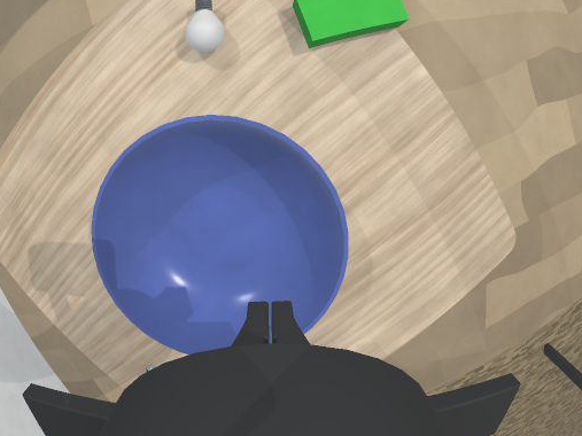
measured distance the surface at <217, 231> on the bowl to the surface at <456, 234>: 20 cm
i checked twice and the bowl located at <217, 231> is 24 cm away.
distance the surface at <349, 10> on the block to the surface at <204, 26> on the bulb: 10 cm
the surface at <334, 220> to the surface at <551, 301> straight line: 33 cm
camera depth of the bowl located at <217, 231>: 24 cm
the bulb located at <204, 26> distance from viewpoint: 18 cm
